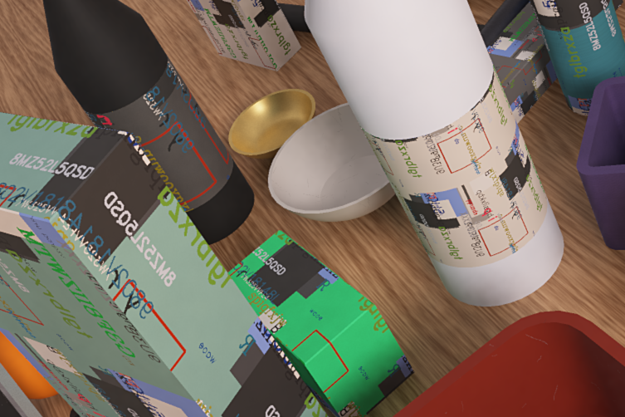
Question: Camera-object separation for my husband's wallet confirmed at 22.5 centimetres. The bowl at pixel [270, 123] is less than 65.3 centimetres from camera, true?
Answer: No.

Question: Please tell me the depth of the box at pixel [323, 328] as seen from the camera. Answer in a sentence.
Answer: Its depth is about 69.8 centimetres.

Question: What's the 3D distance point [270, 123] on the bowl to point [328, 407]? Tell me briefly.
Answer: Approximately 33.9 centimetres.

